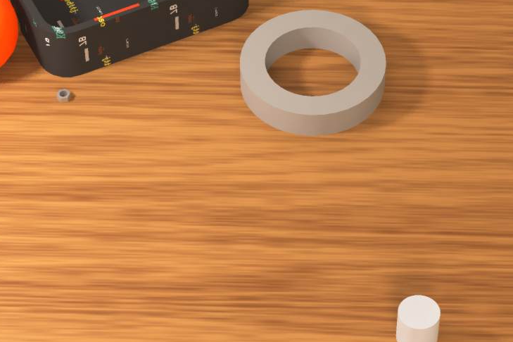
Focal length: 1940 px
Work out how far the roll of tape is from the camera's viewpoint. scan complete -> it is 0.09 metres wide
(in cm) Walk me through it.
True size ≈ 9.0 cm, as given
Endpoints: (240, 72), (385, 72)
Apparent size = 385 - 240 = 145 px
Depth = focal length · true size / apparent size = 1940 · 9.0 / 145 = 120.4 cm
